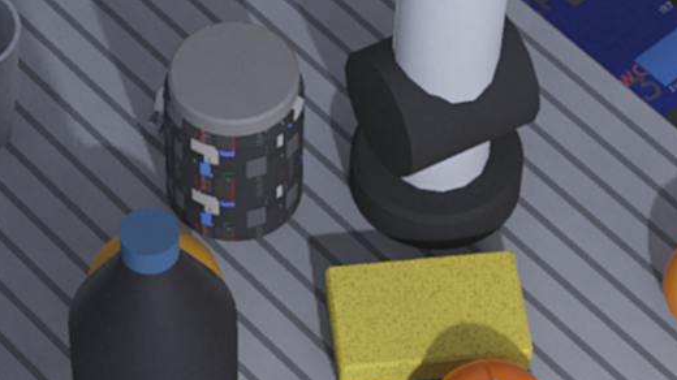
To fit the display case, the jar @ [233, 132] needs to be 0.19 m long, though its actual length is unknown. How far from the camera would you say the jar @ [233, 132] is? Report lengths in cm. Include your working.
Physical size ≈ 13.8 cm
Edge pixels: (233, 22), (233, 241)
Apparent size = 241 - 22 = 219 px
Focal length ≈ 3240 px
Depth = focal length * physical size / apparent size = 3240 * 13.8 / 219 = 204.2 cm
